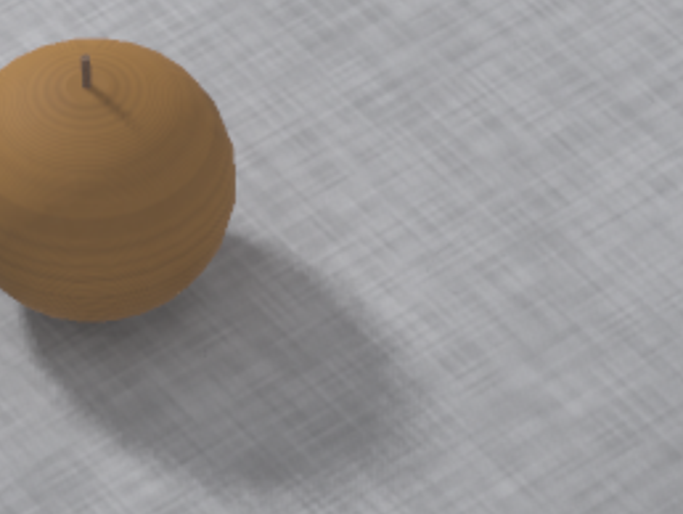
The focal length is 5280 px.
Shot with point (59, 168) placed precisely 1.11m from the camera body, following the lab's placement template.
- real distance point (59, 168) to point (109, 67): 0.03m.
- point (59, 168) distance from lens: 1.11m.
